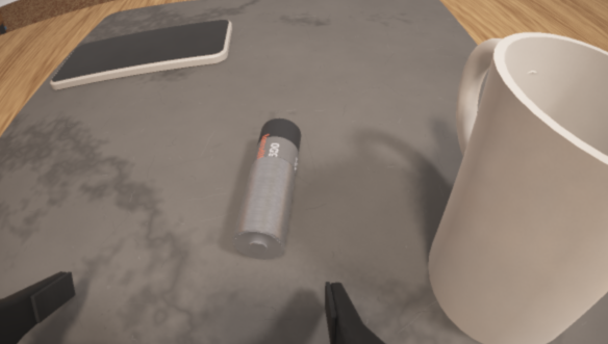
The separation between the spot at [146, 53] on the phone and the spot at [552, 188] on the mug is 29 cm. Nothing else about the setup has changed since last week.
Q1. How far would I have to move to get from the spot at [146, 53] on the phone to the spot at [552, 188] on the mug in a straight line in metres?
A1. It comes to 0.29 metres.

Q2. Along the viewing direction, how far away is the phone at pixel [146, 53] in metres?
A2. It's 0.279 metres away.

